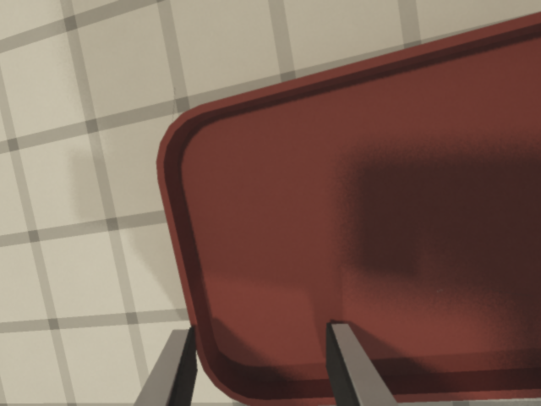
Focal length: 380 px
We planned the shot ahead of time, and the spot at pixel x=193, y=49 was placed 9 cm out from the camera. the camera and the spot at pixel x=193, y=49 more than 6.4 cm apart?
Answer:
yes
